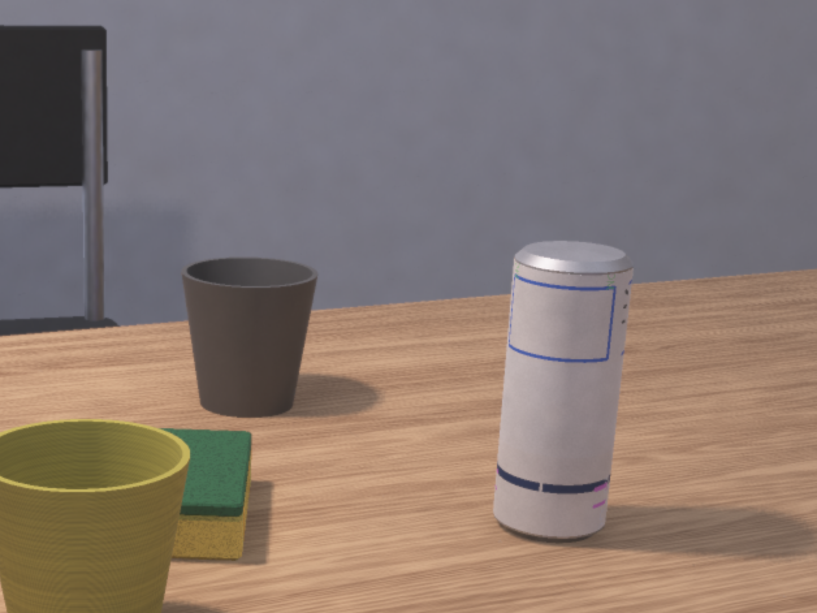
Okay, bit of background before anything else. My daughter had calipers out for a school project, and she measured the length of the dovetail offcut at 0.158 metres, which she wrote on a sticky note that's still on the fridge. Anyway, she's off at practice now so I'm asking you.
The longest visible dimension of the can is 0.138 metres.
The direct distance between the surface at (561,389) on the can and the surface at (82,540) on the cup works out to 0.244 metres.
